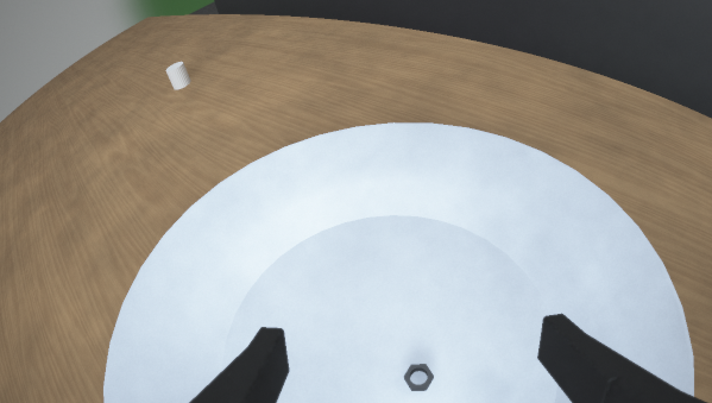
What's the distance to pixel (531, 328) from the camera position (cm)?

12.7 centimetres.

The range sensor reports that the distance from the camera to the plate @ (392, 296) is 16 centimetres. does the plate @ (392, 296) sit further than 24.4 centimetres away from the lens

Nope.

